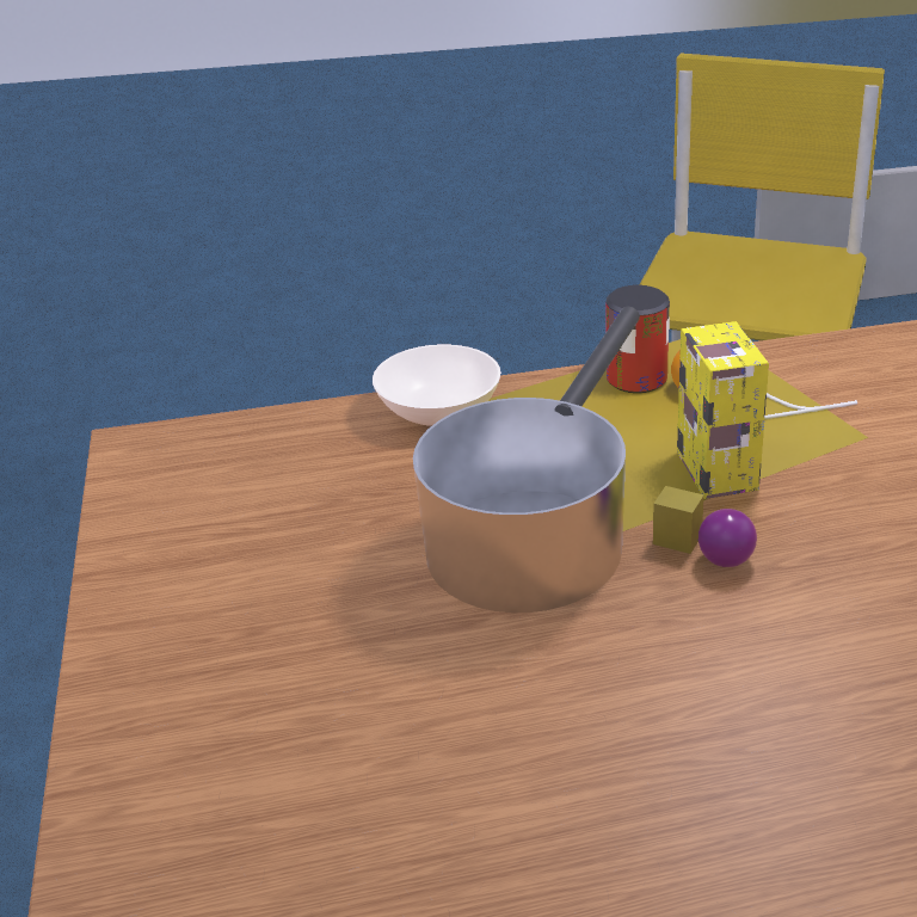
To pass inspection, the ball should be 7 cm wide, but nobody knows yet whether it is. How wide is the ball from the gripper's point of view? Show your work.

Depth ≈ 121.3 cm
Endpoints: (699, 537), (756, 537)
Apparent size = 756 - 699 = 57 px
Focal length ≈ 1270 px
Physical size = depth × apparent size / focal length = 121.3 × 57 / 1270 = 5.4 cm
